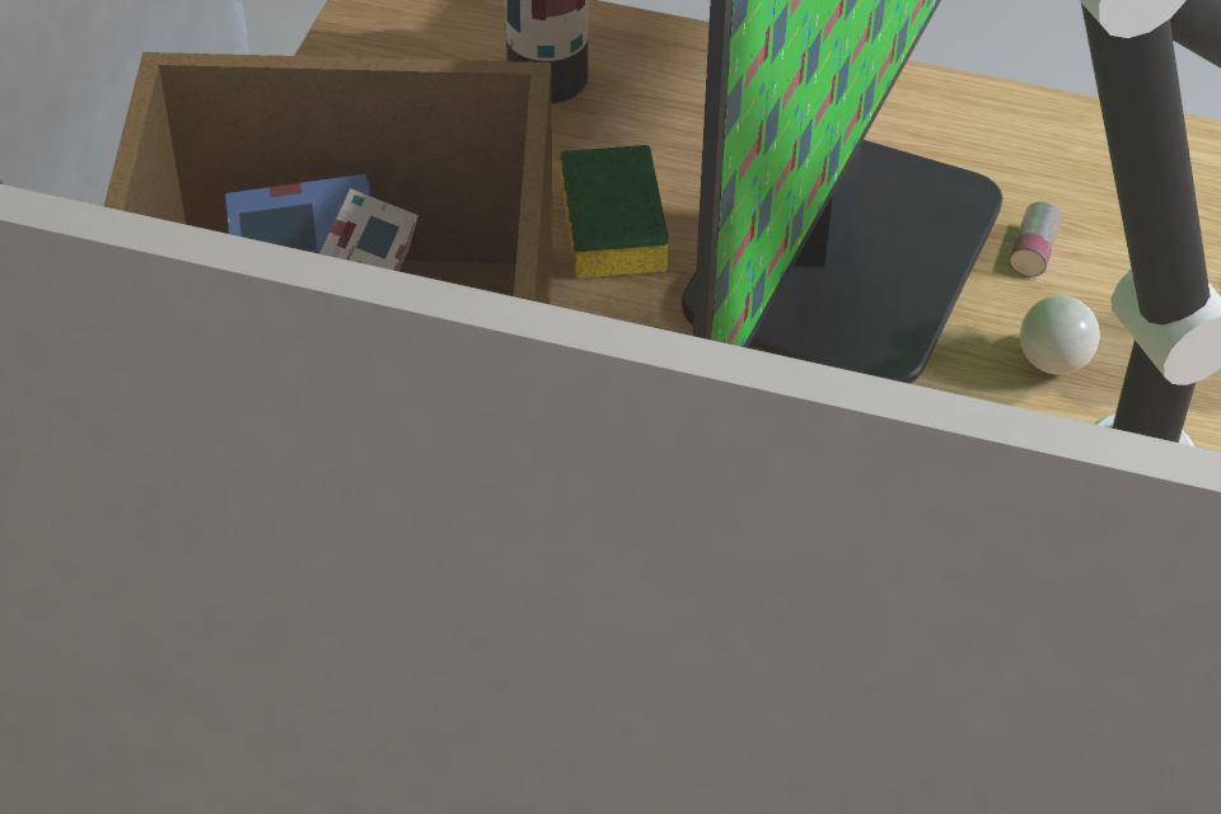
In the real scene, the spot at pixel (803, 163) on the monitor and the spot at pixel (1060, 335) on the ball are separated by 0.8 feet, point to point.
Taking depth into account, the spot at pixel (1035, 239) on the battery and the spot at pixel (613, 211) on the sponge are 0.9 feet apart.
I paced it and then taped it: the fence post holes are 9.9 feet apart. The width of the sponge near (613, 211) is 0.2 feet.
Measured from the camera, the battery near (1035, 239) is 4.9 feet away.
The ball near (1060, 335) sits 4.6 feet from the camera.
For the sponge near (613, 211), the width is 0.2 feet.
